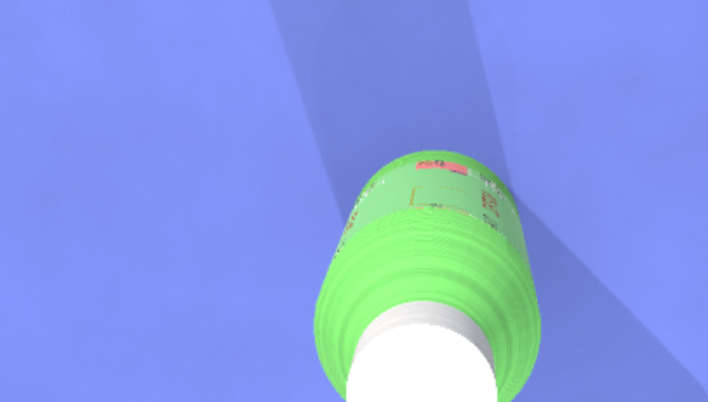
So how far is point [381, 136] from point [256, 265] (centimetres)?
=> The segment joining point [381, 136] and point [256, 265] has a length of 5.7 centimetres.
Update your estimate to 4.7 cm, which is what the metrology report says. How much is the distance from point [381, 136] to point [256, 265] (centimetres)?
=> The straight-line distance between point [381, 136] and point [256, 265] is 4.7 centimetres.
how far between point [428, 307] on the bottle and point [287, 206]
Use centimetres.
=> The segment joining point [428, 307] on the bottle and point [287, 206] has a length of 9.3 centimetres.
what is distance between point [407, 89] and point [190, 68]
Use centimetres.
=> As the crow flies, point [407, 89] to point [190, 68] is 5.4 centimetres.
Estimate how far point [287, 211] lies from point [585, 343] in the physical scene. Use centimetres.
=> The segment joining point [585, 343] and point [287, 211] has a length of 8.4 centimetres.
